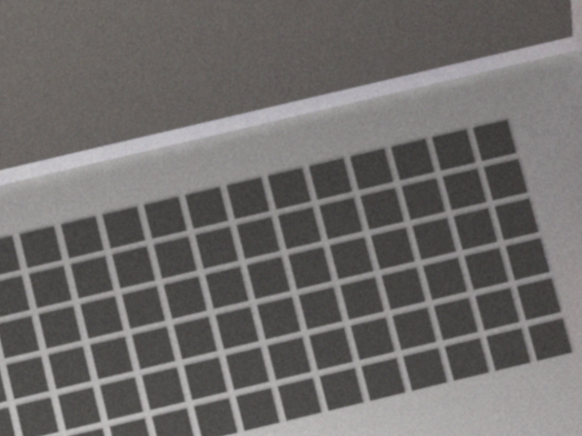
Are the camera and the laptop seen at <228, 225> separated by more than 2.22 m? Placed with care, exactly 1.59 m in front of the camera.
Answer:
No.
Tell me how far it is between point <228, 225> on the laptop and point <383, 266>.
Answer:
0.07 m.
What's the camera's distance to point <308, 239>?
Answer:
1.59 m.
